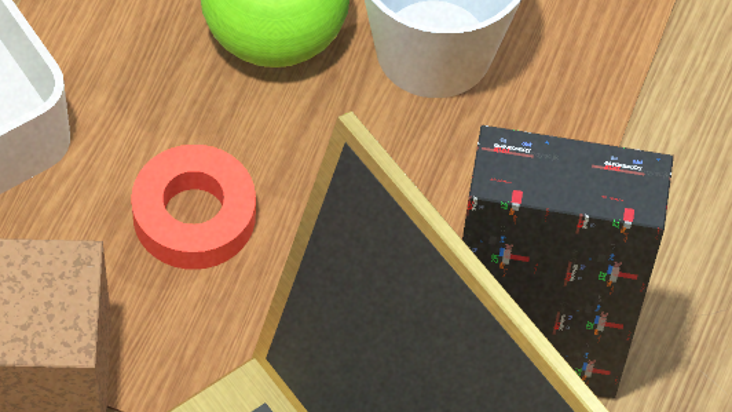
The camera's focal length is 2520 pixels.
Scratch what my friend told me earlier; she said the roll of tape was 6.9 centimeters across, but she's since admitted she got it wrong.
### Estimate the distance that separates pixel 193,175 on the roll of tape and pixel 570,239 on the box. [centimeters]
Around 25.3 centimeters

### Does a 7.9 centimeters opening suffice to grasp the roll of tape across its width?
Yes

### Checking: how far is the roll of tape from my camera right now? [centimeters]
Around 133.1 centimeters

